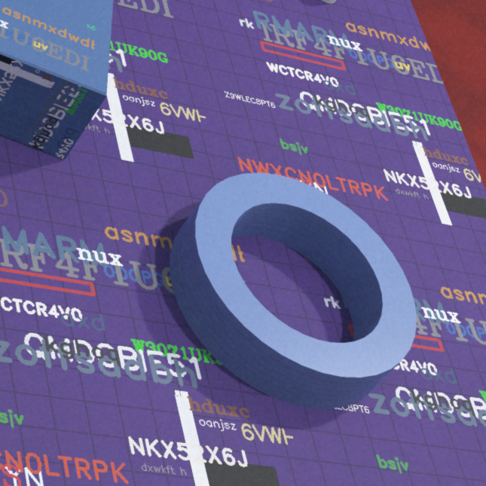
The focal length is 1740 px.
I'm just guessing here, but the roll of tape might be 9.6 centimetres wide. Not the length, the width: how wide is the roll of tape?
Around 10.8 centimetres
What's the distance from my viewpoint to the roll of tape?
Around 71.9 centimetres
